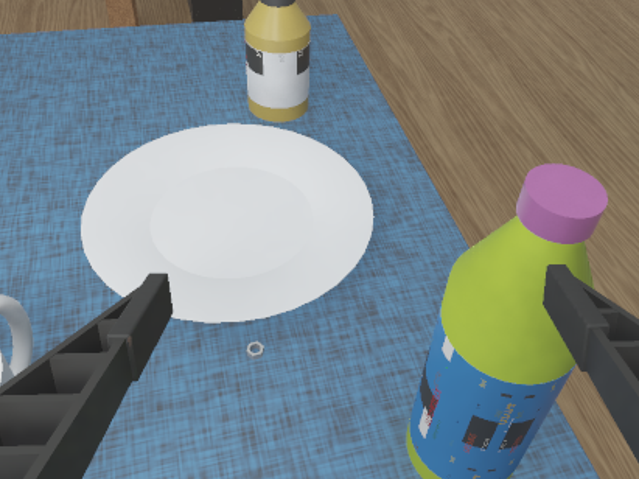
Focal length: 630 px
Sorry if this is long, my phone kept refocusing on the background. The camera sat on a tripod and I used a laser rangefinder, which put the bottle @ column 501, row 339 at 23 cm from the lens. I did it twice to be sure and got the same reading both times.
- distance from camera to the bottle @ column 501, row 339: 23 cm.
